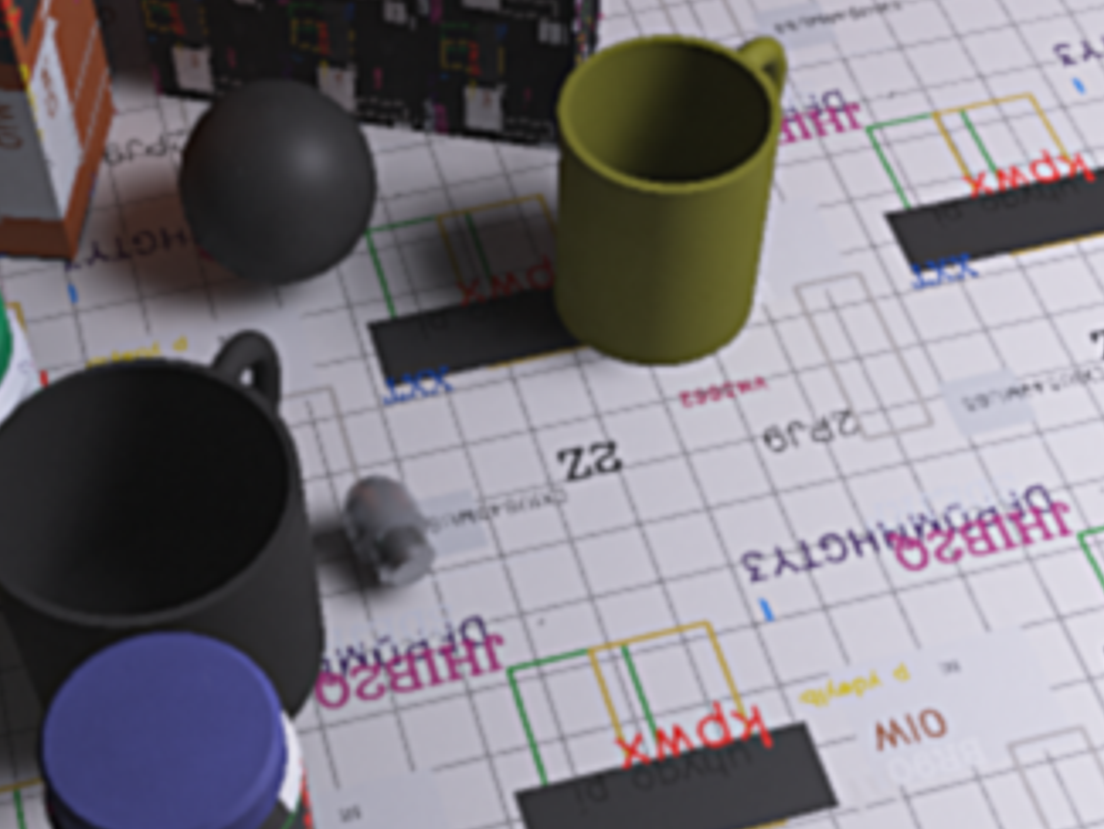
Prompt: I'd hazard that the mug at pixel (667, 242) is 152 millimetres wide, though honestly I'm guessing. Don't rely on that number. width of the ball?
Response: 64 millimetres.

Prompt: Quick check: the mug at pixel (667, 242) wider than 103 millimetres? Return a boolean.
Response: False

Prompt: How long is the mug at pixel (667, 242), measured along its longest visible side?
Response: 104 millimetres.

